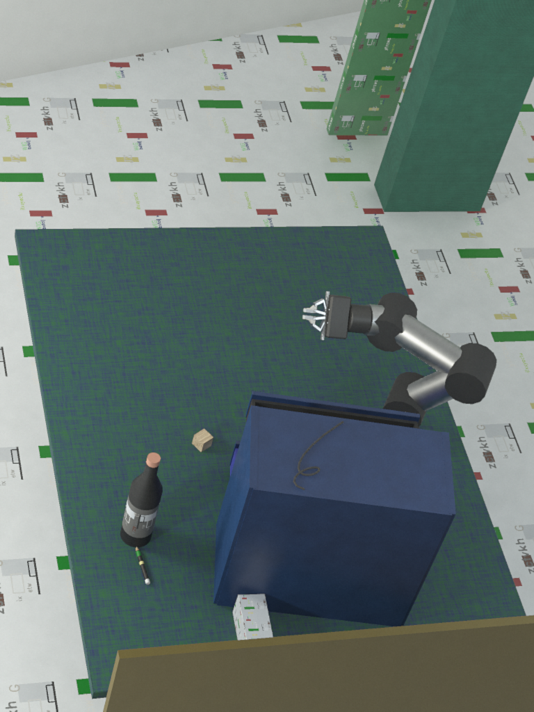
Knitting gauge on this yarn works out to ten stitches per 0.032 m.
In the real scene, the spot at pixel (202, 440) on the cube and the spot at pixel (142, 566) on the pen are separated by 0.41 m, point to point.
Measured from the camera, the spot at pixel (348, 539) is 3.72 m away.
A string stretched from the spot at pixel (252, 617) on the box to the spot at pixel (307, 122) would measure 2.78 m.
